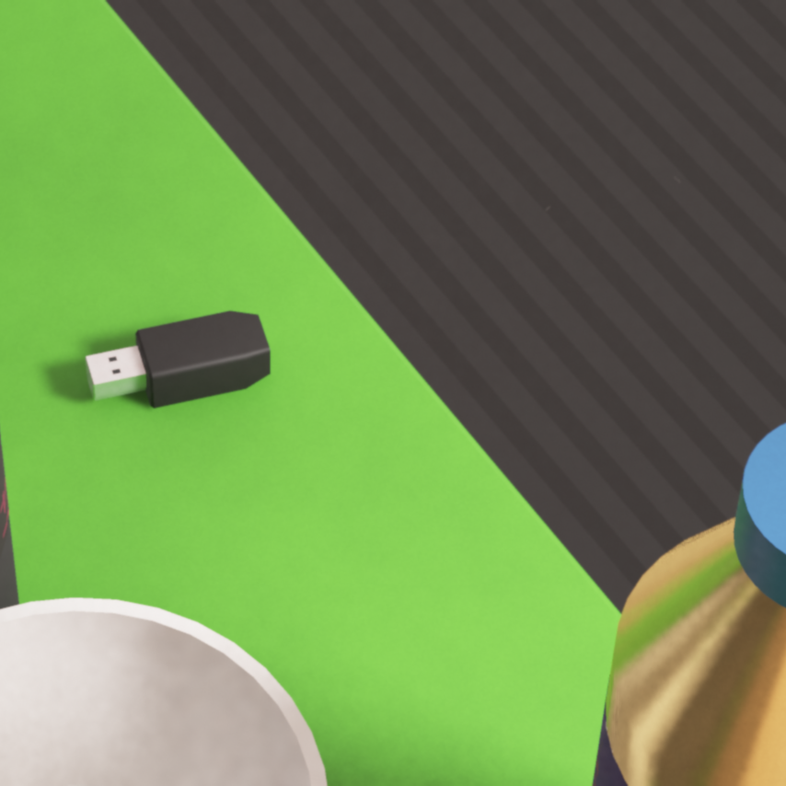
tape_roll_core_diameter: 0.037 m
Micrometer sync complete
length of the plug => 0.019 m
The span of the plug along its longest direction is 0.019 m.
